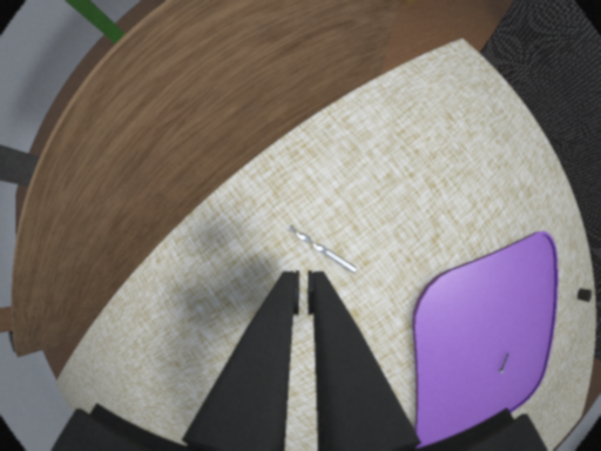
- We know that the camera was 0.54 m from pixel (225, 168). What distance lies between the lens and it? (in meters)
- 0.54 m.
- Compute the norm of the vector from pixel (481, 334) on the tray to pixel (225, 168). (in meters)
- Approx. 0.626 m.
